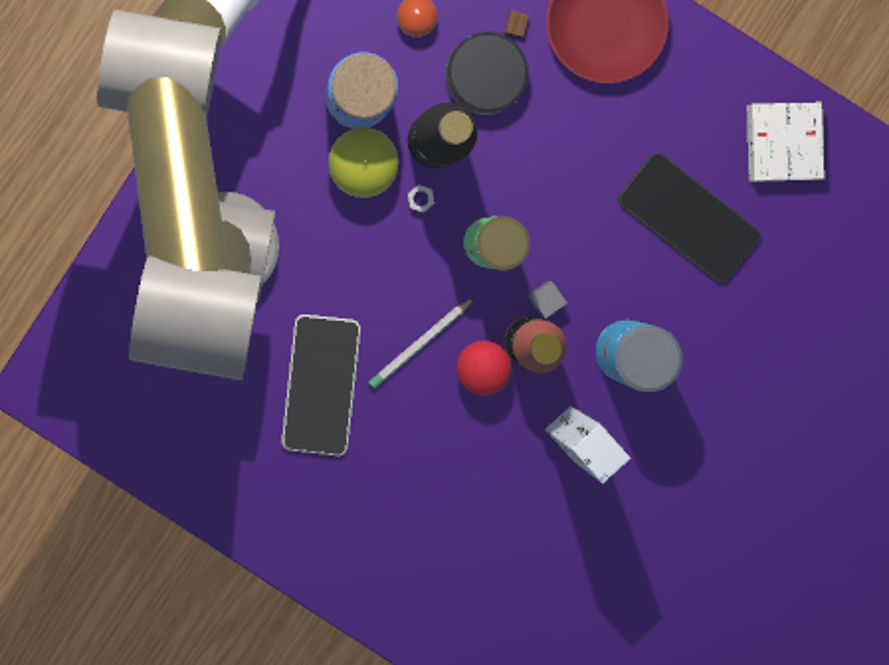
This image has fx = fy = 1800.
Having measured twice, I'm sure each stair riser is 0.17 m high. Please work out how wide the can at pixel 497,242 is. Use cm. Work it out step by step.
Distance from the camera ≈ 177.1 cm
Edge pixels: (496, 216), (496, 268)
Span in pixels = 268 - 216 = 52 px
Physical span = distance from the camera * span in pixels / focal length = 177.1 * 52 / 1800 = 5.1 cm
